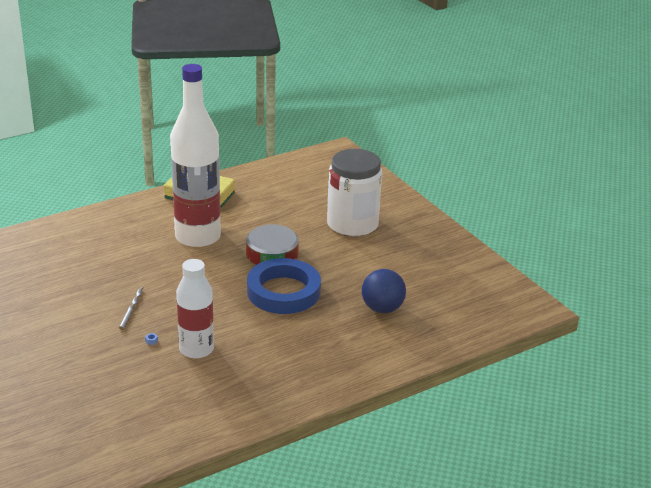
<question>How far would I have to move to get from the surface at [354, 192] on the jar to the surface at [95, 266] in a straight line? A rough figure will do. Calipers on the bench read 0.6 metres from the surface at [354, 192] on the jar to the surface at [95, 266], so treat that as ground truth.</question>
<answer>0.6 metres</answer>
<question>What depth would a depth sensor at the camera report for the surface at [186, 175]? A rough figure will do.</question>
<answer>2.4 metres</answer>
